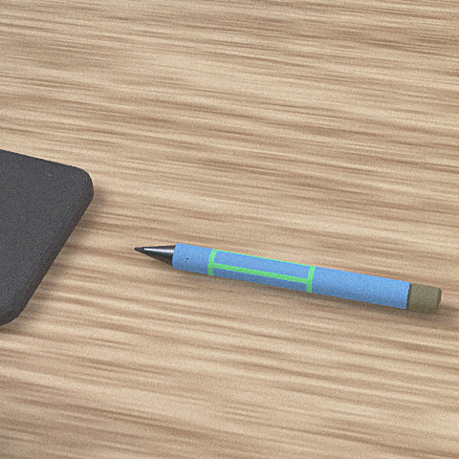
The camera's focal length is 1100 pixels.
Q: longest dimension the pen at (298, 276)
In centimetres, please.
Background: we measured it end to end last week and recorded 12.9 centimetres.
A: 12.9 centimetres
